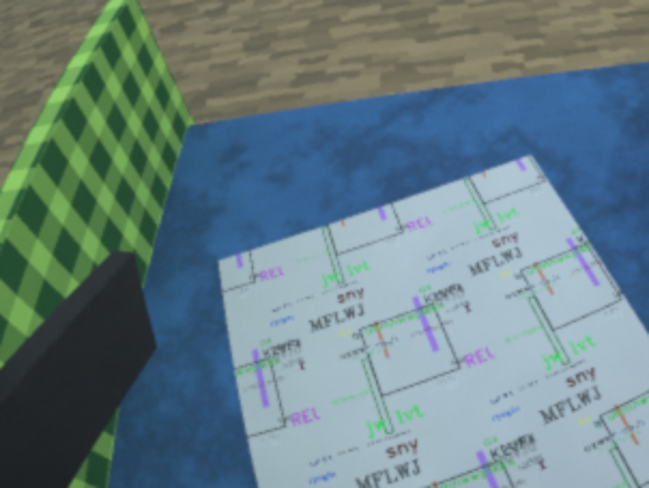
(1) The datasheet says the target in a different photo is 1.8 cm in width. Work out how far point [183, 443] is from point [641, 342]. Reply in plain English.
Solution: It comes to 24.3 cm.
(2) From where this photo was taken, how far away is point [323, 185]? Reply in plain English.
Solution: Around 37.9 cm.
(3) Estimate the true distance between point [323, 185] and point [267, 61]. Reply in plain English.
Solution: About 142.3 cm.
